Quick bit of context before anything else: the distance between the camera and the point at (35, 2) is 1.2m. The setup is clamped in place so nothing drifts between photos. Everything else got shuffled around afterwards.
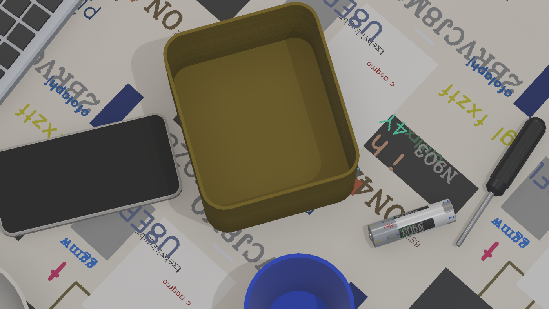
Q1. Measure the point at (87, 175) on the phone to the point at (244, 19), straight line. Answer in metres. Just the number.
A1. 0.15

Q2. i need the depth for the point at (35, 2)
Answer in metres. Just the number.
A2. 1.2

